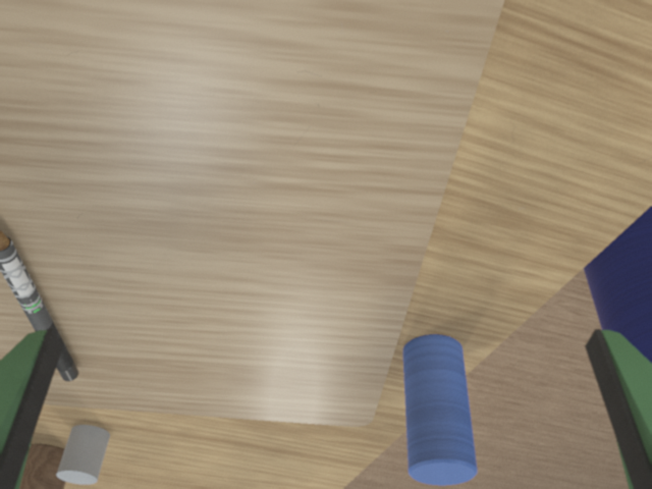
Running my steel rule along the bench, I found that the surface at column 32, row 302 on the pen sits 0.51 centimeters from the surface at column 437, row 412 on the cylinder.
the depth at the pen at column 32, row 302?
29 centimeters
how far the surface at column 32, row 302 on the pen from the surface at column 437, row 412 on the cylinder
I think there's been a mix-up: it looks like 21 centimeters, not 0.51 centimeters.
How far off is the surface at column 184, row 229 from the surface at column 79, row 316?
10 centimeters
